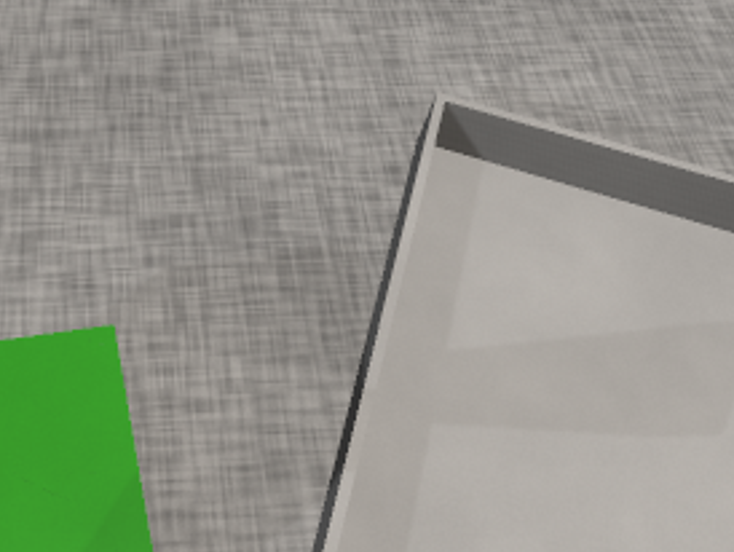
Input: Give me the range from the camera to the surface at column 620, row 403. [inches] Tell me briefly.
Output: It's about 10.7 in away.
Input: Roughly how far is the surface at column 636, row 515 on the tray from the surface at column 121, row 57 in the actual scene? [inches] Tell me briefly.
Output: approx 7.9 in
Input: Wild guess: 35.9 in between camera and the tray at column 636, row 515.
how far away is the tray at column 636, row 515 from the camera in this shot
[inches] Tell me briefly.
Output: It's about 10 in away.
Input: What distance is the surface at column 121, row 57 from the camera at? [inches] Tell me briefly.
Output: Estimated at 11.9 in.
